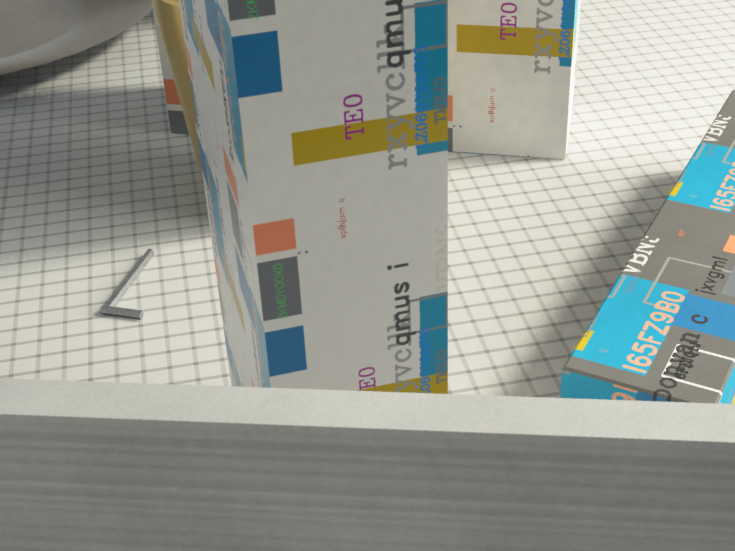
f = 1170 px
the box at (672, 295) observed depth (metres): 0.371
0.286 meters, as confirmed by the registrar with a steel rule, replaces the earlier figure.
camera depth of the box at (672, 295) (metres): 0.286
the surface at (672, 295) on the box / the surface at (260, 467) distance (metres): 0.153
